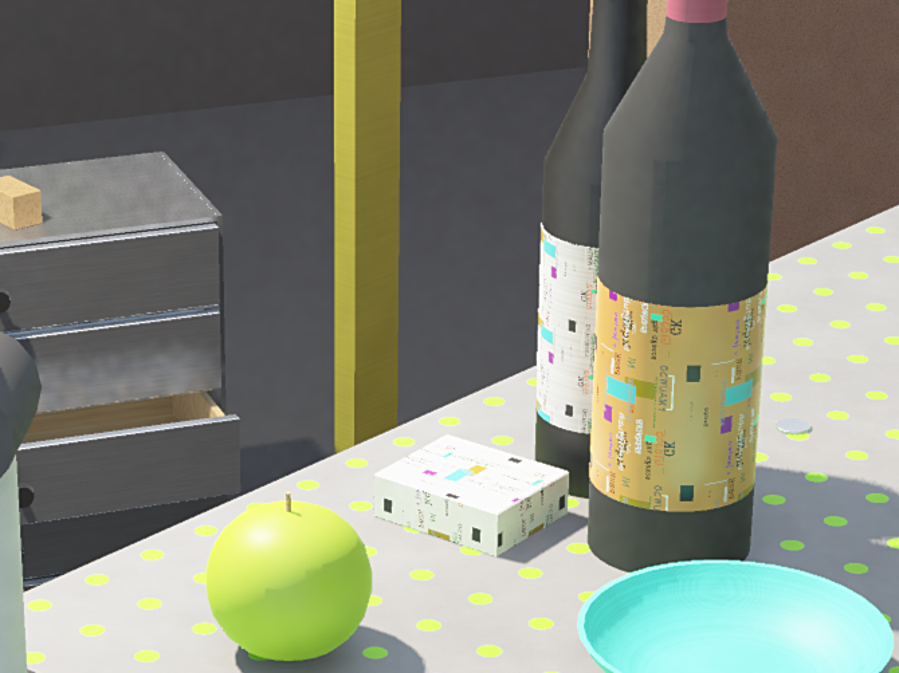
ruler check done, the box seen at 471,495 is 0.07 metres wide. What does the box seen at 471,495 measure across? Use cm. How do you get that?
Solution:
Physical size ~ 7.0 cm, as given
No estimate is needed, so the answer is 7.0 cm.
